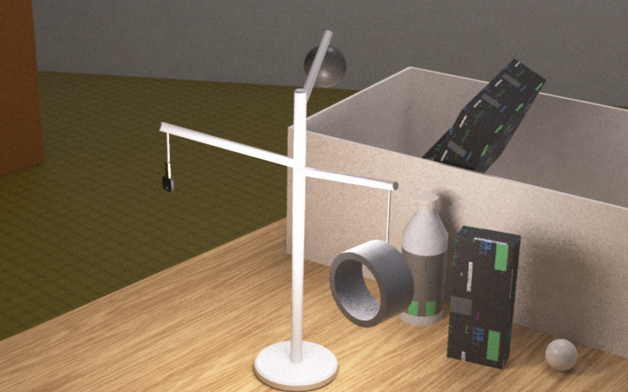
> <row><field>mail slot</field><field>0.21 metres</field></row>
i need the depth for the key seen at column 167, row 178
About 1.42 metres.
